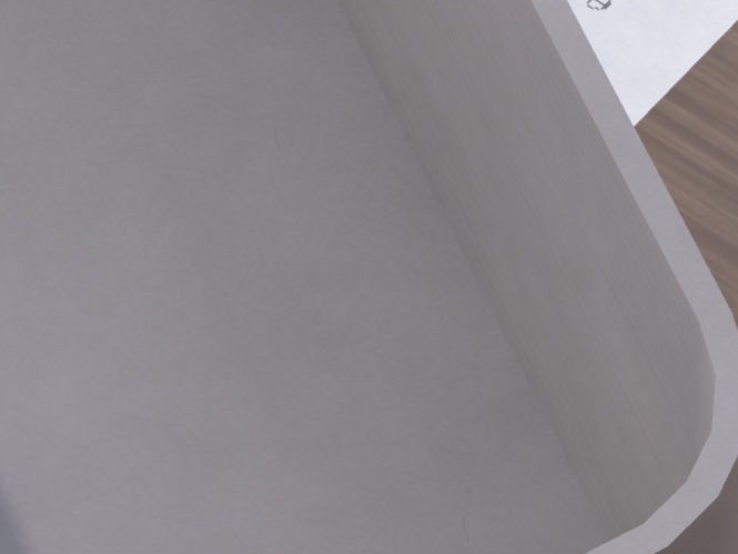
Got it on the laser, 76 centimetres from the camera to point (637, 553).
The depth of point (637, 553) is 76 centimetres.
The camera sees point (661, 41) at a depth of 92 centimetres.
